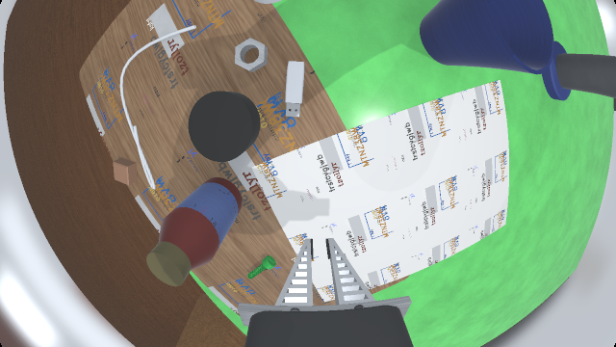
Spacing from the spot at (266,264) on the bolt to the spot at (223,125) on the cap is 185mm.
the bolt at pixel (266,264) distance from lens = 272mm
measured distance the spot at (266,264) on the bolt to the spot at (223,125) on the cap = 185mm
